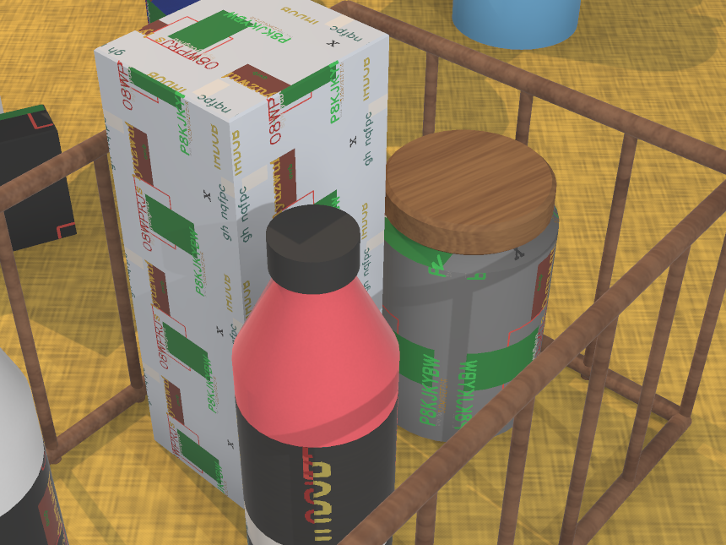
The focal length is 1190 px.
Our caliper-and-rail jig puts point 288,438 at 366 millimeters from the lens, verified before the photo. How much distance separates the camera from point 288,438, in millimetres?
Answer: 366 millimeters
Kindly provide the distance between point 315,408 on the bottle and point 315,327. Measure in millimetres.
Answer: 25 millimeters
